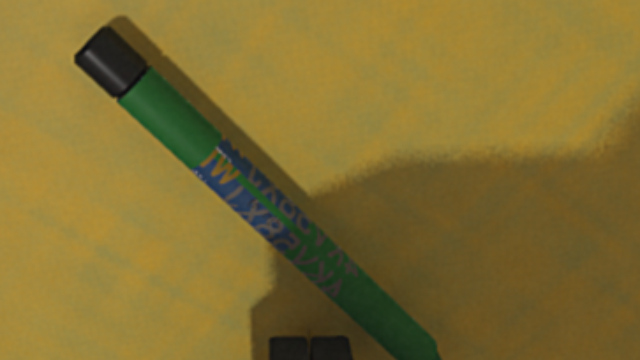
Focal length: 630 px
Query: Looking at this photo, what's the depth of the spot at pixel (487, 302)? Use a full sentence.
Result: The spot at pixel (487, 302) sits 0.157m from the camera.
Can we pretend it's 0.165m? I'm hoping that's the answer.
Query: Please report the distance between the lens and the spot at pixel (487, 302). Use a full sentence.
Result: The z-distance from the camera to the spot at pixel (487, 302) is 0.157m.
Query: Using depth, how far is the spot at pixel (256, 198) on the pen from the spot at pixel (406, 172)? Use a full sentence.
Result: The distance from the spot at pixel (256, 198) on the pen to the spot at pixel (406, 172) is 0.034m.
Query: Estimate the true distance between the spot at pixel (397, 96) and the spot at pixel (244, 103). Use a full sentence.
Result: In the real scene, the spot at pixel (397, 96) and the spot at pixel (244, 103) are separated by 0.031m, point to point.
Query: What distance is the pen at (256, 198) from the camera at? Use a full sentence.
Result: The camera sees the pen at (256, 198) at a depth of 0.127m.
